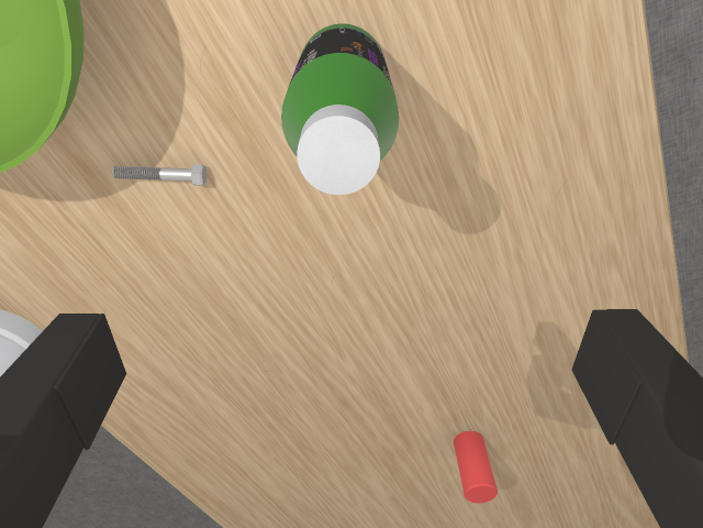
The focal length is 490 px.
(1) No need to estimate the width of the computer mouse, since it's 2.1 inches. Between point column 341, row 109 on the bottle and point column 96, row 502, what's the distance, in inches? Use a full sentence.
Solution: Measured point to point, point column 341, row 109 on the bottle and point column 96, row 502 are 102.2 inches apart.
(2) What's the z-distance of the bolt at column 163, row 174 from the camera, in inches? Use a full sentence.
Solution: Seen from the camera, the bolt at column 163, row 174 lies at a depth of 12.1 inches.
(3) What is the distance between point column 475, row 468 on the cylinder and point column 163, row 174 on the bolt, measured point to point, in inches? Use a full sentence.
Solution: Measured in 3D, the distance from point column 475, row 468 on the cylinder to point column 163, row 174 on the bolt is 13.9 inches.
